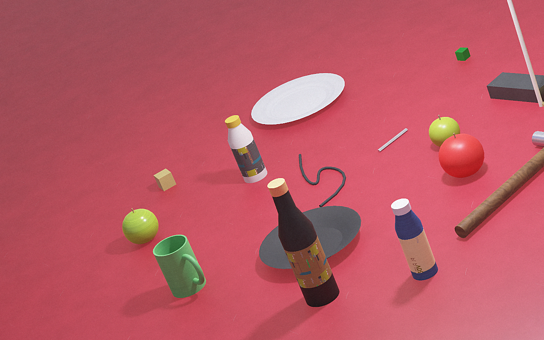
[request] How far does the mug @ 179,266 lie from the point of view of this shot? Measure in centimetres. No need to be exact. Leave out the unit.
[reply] 246
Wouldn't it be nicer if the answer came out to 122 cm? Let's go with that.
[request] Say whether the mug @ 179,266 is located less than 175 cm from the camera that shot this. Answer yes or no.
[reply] No
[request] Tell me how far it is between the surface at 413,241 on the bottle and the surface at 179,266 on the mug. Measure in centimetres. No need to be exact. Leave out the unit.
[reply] 46
